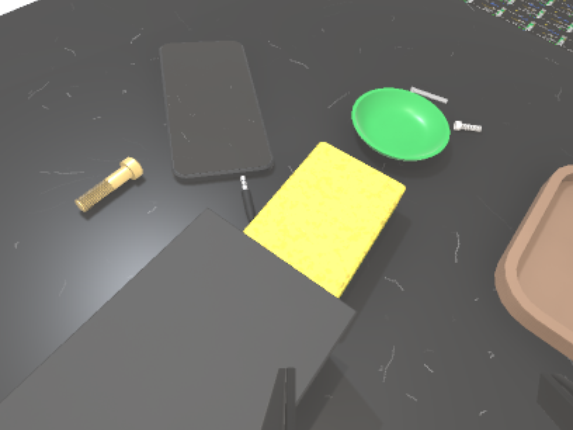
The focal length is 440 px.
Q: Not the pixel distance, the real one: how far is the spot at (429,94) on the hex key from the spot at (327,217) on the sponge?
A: about 19.5 cm
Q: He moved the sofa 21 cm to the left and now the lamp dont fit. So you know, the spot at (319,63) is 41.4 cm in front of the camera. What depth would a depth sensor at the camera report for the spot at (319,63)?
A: 41.4 cm
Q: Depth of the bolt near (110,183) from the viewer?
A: about 30.1 cm
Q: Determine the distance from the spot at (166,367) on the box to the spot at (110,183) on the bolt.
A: about 16.2 cm
